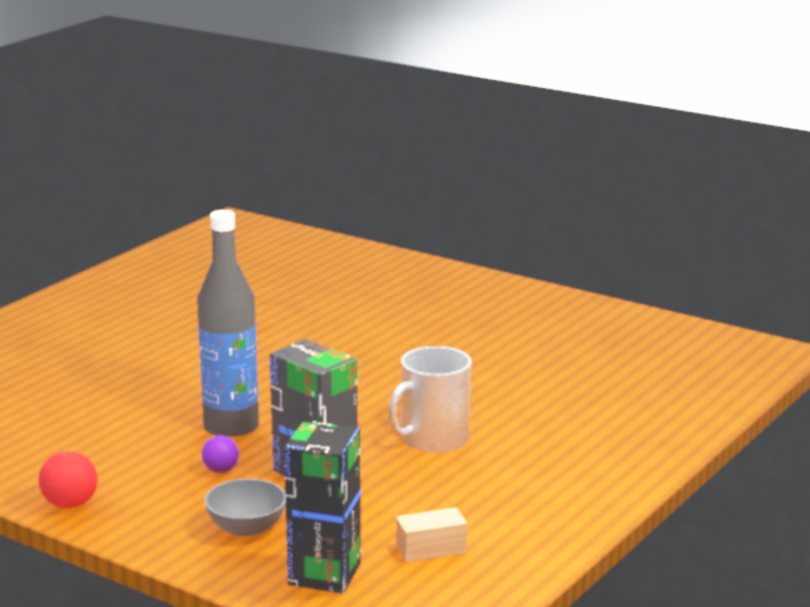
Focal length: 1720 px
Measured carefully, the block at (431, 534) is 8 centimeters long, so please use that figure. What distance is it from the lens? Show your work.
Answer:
Actual size ≈ 8.0 cm (your figure)
Opposite edges: (397, 540), (466, 529)
Apparent size = √((466 - 397)² + (540 - 529)²) = 70 px
Distance = focal length · actual size / apparent size = 1720 · 8.0 / 70 = 196.6 cm
